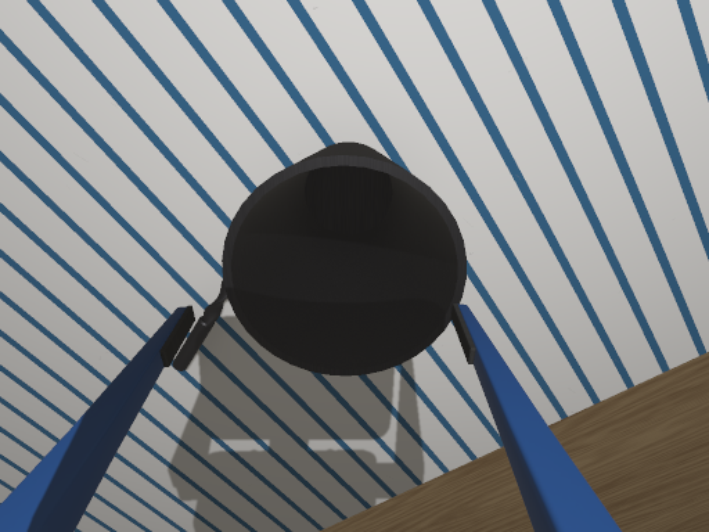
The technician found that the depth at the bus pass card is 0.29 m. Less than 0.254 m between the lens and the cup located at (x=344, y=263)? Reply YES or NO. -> YES
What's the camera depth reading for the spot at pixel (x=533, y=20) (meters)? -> approx. 0.203 m
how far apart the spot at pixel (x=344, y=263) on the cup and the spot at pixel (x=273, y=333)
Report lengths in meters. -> approx. 0.074 m
